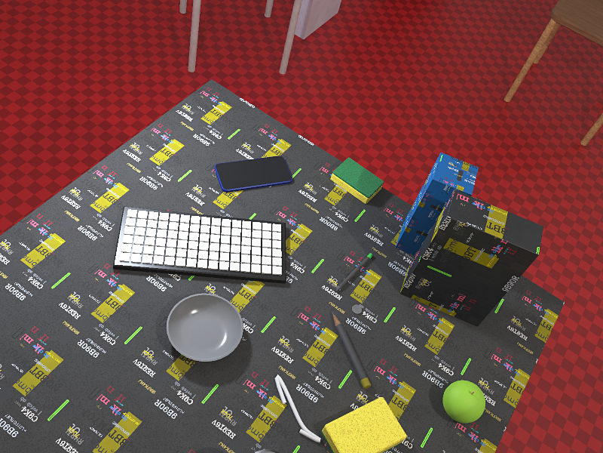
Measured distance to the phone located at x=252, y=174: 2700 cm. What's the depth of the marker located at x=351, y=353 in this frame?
I'd estimate 110.8 cm.
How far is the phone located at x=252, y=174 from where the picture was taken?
It looks closer to 131.1 cm, so I'd double-check that 2700 cm.
